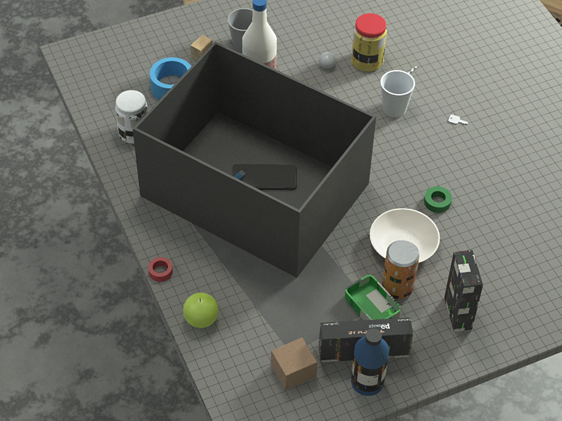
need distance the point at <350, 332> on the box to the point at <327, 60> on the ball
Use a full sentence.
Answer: From the point at <350, 332> on the box to the point at <327, 60> on the ball it is 2.6 feet.
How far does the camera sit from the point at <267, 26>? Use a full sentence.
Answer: The distance from the camera to the point at <267, 26> is 9.1 feet.
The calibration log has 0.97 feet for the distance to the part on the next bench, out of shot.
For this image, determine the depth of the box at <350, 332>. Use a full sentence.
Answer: Seen from the camera, the box at <350, 332> lies at a depth of 8.1 feet.
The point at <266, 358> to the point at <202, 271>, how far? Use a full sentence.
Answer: The Euclidean distance from the point at <266, 358> to the point at <202, 271> measures 0.8 feet.
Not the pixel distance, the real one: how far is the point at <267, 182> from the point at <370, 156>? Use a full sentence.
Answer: Between the point at <267, 182> and the point at <370, 156>, the distance is 0.8 feet.
